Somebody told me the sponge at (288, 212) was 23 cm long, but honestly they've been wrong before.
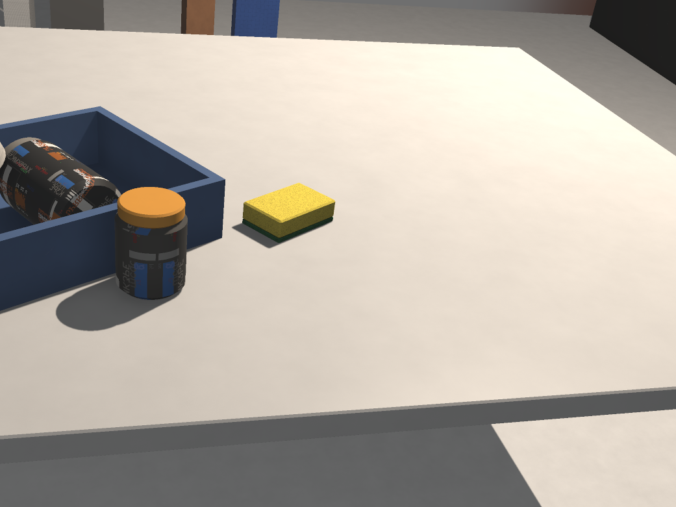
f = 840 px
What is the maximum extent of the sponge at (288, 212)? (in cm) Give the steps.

Distance from the camera ≈ 102.5 cm
Edge pixels: (248, 226), (330, 198)
Span in the image = √((330 − 248)² + (226 − 198)²) = 87 px
Physical span = distance from the camera × span in the image ÷ focal length = 102.5 × 87 ÷ 840 = 10.6 cm
